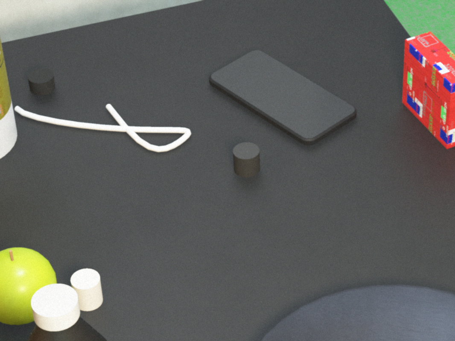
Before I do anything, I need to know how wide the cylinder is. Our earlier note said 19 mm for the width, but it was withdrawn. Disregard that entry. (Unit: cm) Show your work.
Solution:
Depth ≈ 129.8 cm
Endpoints: (233, 160), (259, 159)
Apparent size = √((259 − 233)² + (160 − 159)²) = 26 px
Focal length ≈ 1440 px
Physical size = depth × apparent size ÷ focal length = 129.8 × 26 ÷ 1440 = 2.3 cm
